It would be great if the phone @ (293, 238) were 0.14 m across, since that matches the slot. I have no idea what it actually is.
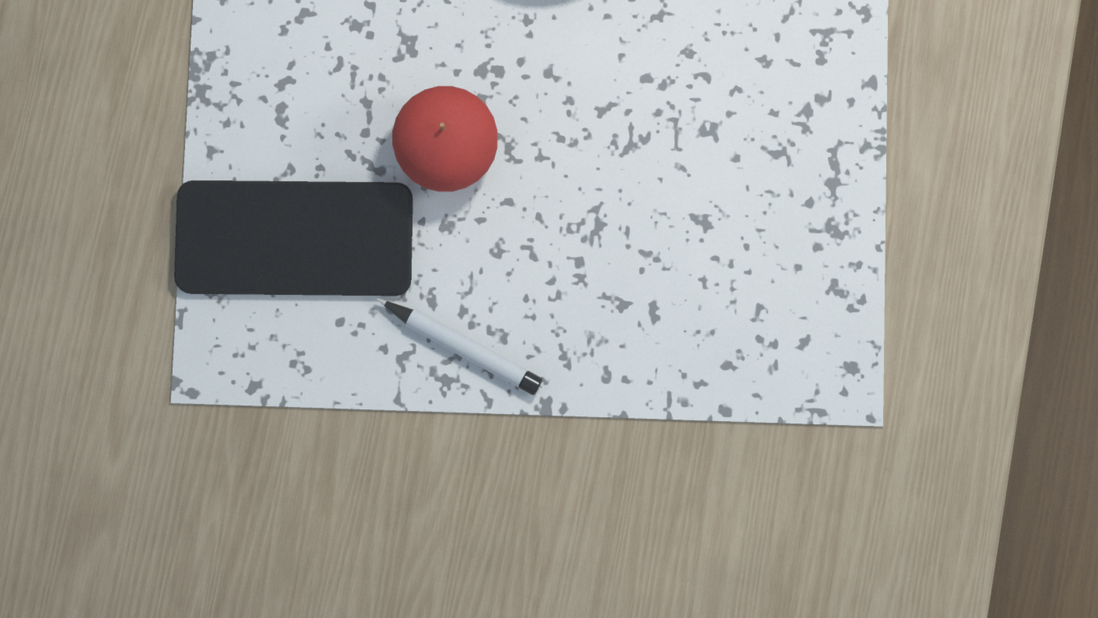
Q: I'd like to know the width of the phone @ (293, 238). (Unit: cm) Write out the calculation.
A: Depth ≈ 125.2 cm
Endpoints: (293, 294), (294, 181)
Size in the image = √((294 − 293)² + (294 − 181)²) = 113 px
Focal length ≈ 2020 px
Actual size = depth × size in the image ÷ focal length = 125.2 × 113 ÷ 2020 = 7.0 cm
